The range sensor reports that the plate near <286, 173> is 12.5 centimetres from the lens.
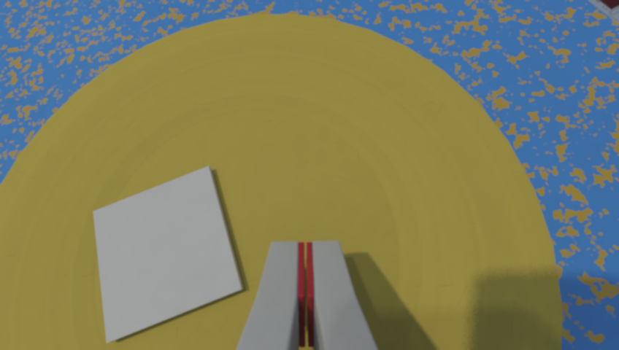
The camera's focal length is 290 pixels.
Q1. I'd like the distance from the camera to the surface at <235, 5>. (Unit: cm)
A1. 16.6cm

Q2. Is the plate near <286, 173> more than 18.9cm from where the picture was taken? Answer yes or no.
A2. No

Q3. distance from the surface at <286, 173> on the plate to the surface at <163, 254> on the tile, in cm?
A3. 5.8cm

